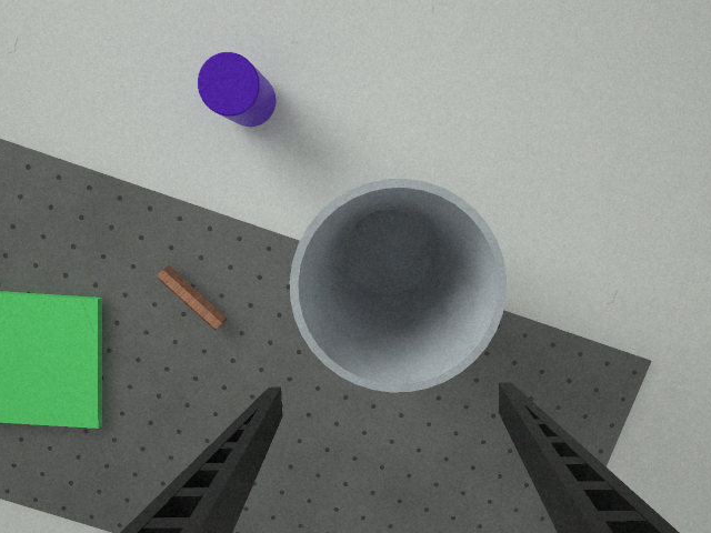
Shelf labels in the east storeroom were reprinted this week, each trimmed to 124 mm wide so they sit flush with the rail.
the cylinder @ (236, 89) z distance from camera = 247 mm.
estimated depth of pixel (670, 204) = 292 mm.
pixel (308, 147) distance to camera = 293 mm.
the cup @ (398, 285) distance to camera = 297 mm.
